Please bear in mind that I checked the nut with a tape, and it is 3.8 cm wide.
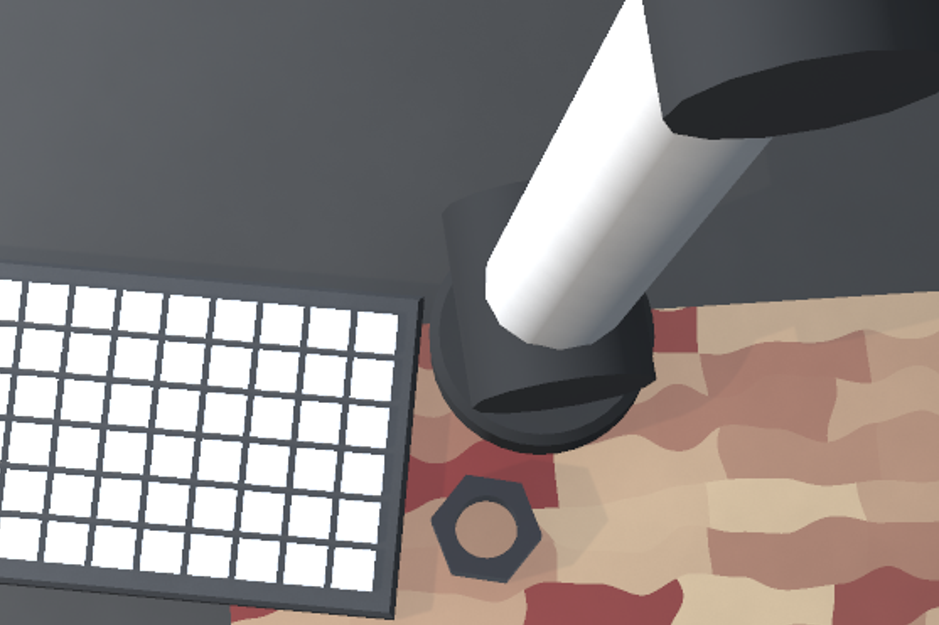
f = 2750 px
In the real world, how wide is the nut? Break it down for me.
Physical span ≈ 3.8 cm (given)
There's nothing to calculate: the width is 3.8 cm.
